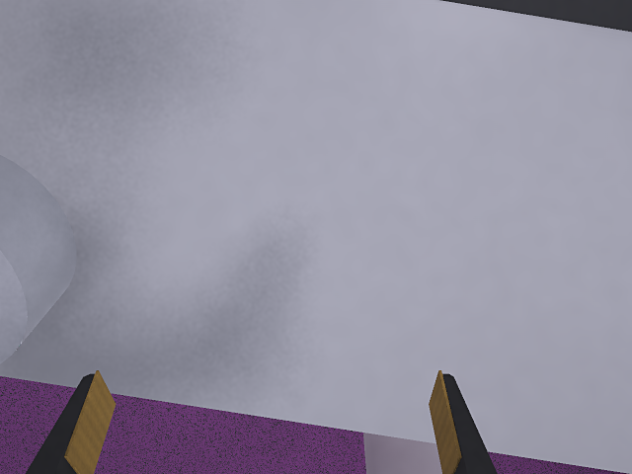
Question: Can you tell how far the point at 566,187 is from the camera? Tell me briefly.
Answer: The point at 566,187 sits about 230 mm away.

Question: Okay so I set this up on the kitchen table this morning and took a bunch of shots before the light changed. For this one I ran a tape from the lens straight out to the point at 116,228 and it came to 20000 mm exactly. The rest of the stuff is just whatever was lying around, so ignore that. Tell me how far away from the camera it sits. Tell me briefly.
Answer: I think there's been a mix-up: it looks like 245 mm, not 20000 mm.

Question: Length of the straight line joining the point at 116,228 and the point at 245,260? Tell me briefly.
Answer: Close to 67 mm.

